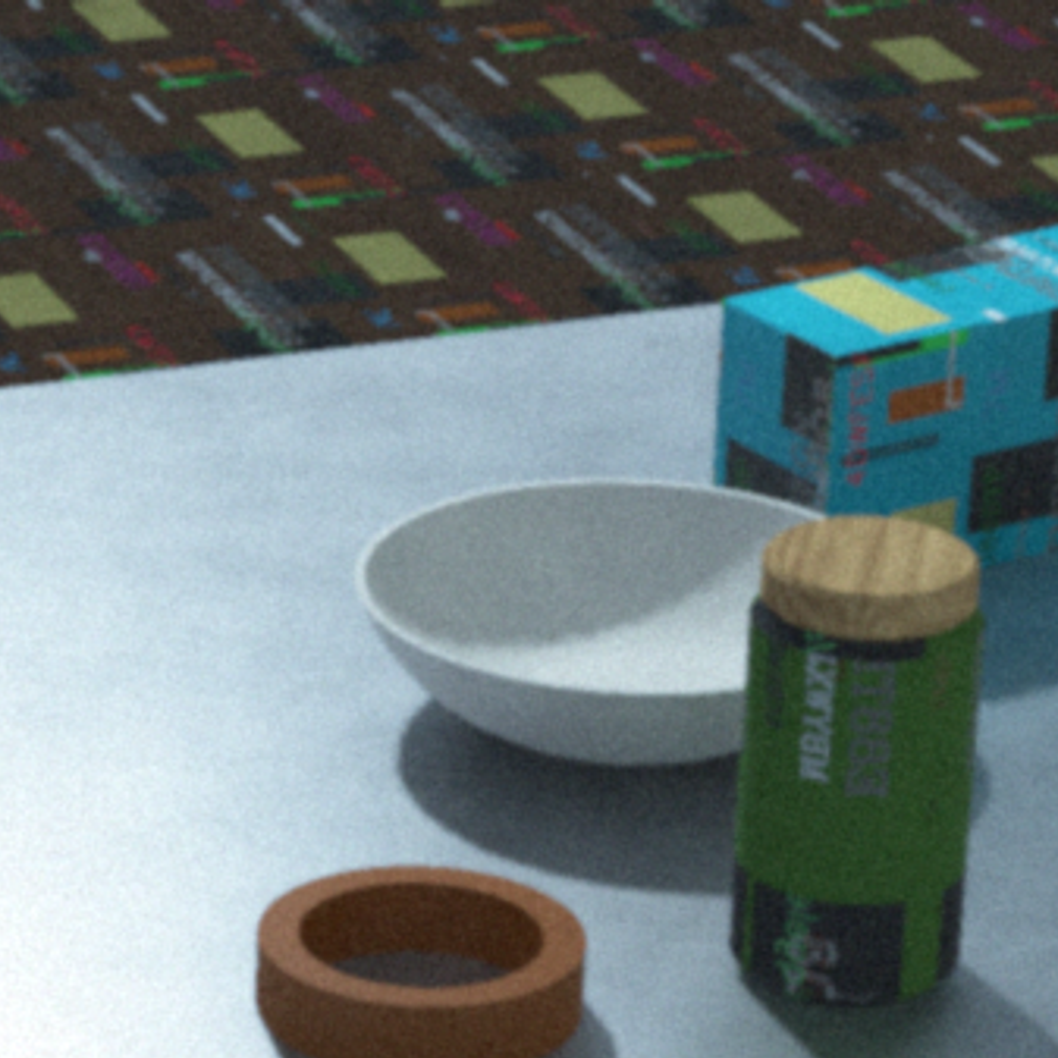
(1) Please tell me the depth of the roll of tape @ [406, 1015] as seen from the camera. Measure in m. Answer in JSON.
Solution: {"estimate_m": 2.3}
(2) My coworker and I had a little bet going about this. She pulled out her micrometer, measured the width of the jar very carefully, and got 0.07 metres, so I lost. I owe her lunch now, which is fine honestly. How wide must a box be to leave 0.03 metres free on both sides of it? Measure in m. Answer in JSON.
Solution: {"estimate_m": 0.13}
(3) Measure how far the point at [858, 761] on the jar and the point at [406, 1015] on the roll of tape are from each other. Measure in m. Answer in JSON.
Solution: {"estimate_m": 0.16}
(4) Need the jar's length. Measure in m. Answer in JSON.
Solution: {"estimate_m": 0.15}
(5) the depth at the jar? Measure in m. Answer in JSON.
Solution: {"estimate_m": 2.33}
